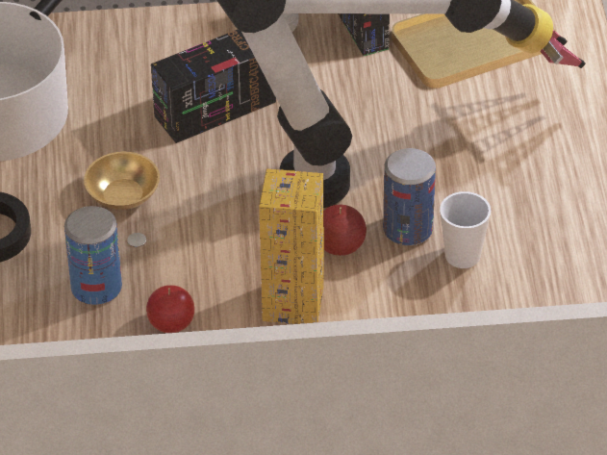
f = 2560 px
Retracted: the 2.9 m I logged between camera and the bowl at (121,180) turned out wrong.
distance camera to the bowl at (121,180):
3.4 m.
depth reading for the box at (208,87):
3.4 m.
